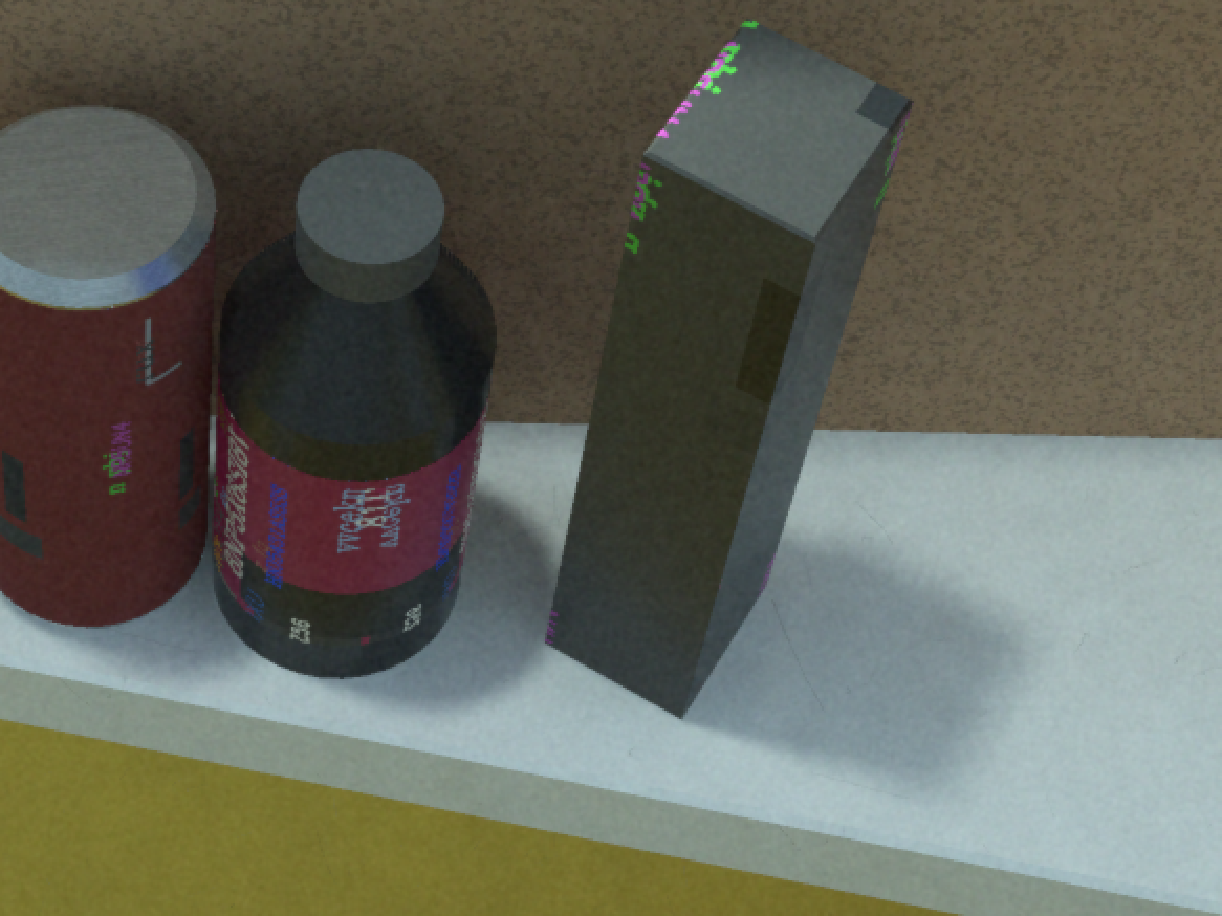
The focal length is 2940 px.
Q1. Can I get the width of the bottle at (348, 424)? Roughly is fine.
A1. approx. 6 cm

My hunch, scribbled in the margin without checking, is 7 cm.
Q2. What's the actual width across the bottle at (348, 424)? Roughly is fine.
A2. approx. 6 cm

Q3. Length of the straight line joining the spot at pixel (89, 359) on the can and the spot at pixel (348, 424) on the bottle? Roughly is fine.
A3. approx. 5 cm

